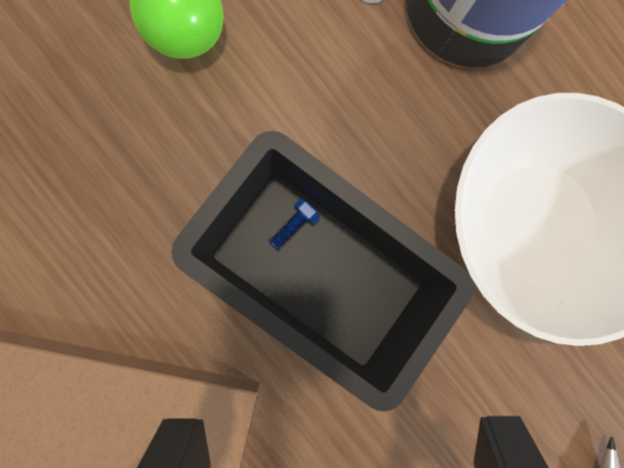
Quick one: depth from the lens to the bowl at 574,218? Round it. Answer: 25 cm
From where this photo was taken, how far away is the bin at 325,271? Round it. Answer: 24 cm
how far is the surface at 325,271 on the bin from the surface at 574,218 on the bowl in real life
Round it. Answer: 14 cm
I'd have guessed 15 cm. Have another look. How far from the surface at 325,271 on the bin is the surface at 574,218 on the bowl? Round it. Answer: 14 cm
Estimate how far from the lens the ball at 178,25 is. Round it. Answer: 22 cm
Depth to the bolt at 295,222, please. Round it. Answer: 23 cm
